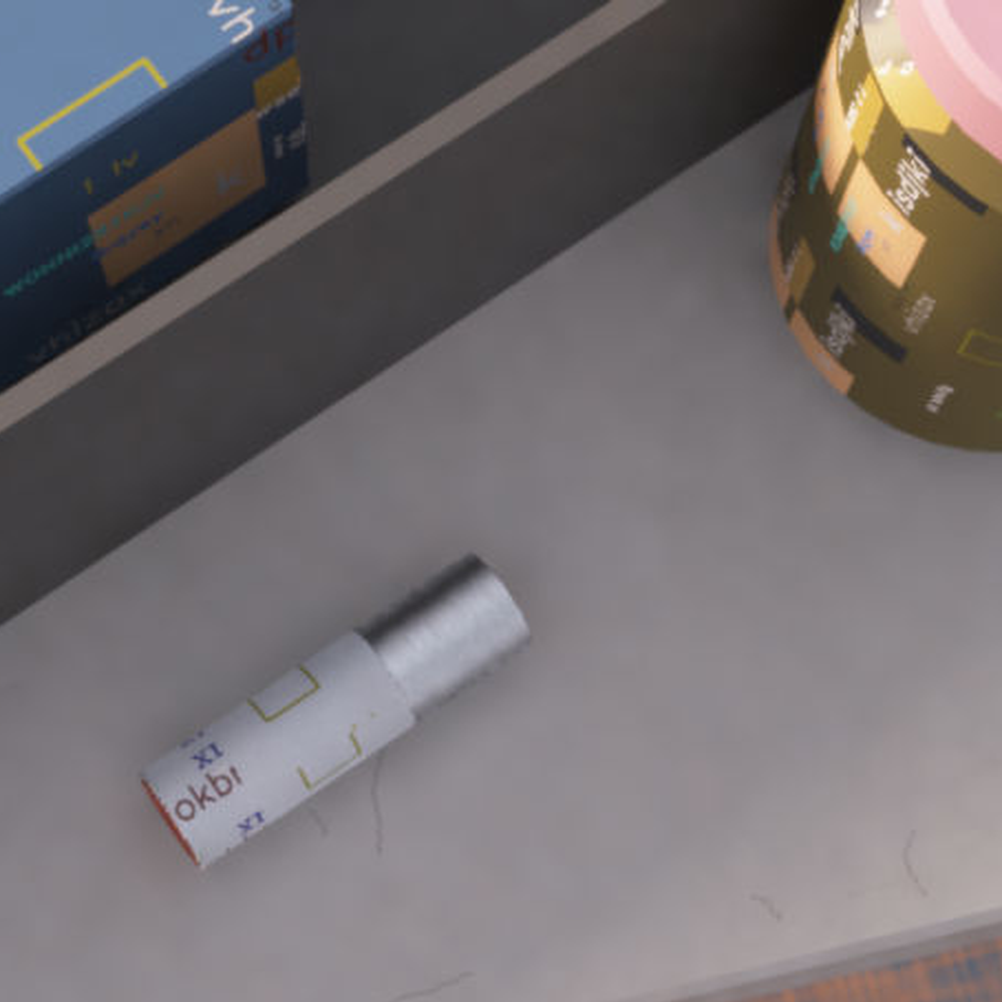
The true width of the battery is 0.7 in.
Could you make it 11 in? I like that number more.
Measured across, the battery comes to 0.7 in.
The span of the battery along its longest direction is 2.6 in.
